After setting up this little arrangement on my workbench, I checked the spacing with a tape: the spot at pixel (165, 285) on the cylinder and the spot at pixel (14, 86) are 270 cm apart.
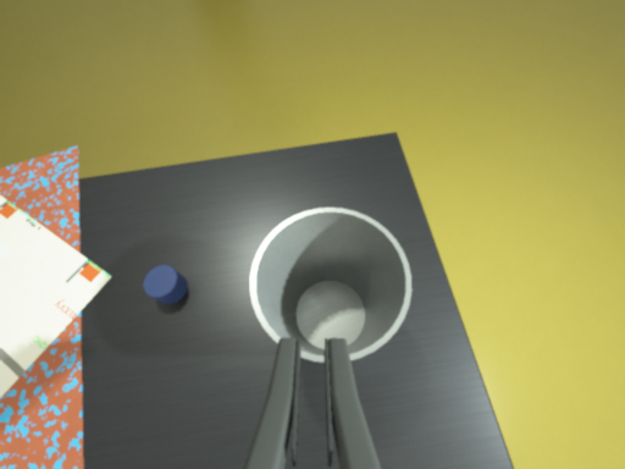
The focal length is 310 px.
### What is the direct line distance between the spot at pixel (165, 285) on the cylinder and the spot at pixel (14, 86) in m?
2.7 m.

